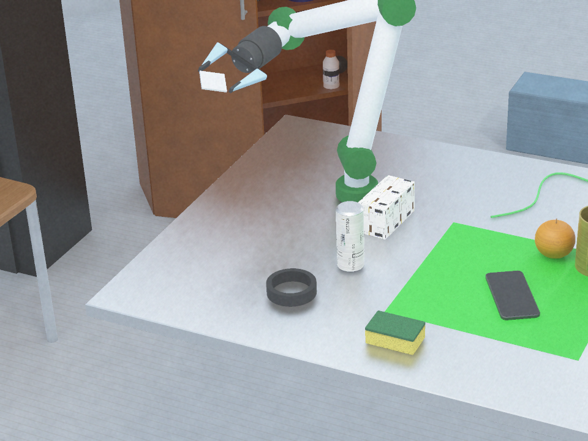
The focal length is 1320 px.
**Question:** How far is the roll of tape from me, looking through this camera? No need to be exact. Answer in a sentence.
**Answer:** That's 245 cm.

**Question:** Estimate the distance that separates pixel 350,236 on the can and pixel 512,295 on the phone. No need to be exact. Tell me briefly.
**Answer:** Roughly 32 cm in a straight line.

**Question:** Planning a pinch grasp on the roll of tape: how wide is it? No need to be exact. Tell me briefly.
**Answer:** About 9 cm across.

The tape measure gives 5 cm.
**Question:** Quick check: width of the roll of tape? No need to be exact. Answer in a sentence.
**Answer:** The stated value is 5 cm.

